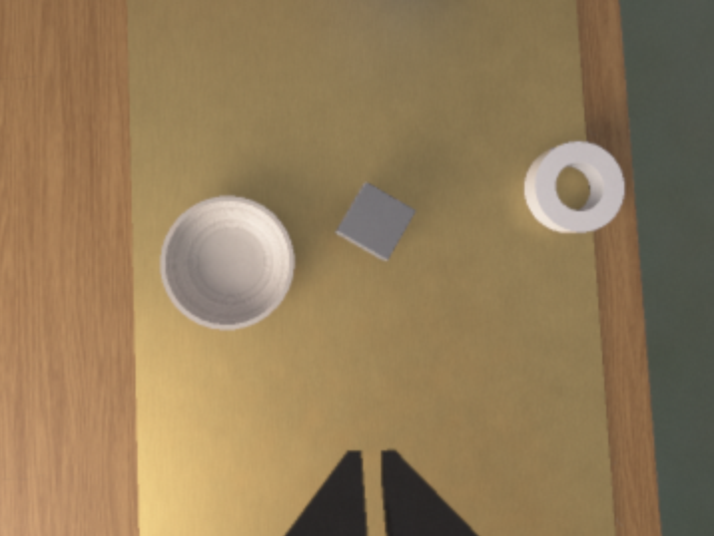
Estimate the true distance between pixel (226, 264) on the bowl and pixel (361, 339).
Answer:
10.2 cm.
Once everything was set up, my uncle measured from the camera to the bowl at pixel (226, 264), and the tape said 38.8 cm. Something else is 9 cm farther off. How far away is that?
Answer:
47.8 cm.
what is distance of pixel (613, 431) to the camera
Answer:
41.9 cm.
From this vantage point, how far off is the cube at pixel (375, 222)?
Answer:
36.3 cm.
